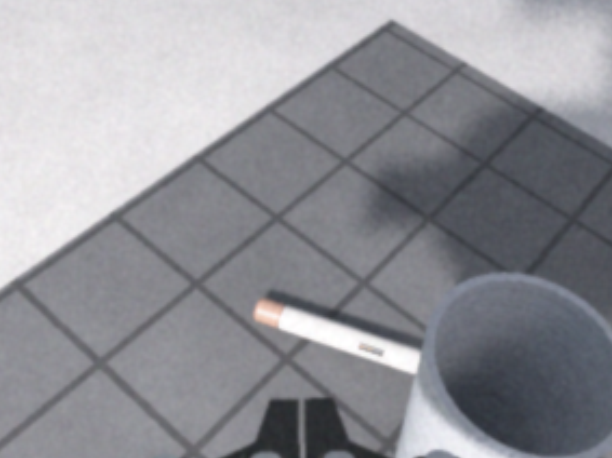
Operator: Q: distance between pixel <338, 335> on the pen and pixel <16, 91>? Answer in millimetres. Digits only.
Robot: 228
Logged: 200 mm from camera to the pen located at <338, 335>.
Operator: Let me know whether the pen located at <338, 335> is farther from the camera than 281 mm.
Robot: No.
